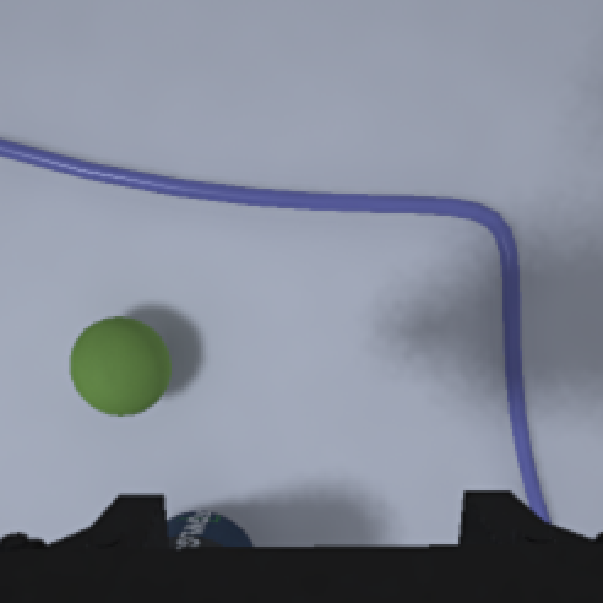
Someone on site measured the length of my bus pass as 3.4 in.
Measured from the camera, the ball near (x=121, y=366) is 9.2 in away.
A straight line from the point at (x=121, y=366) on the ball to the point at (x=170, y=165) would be 3.3 in long.
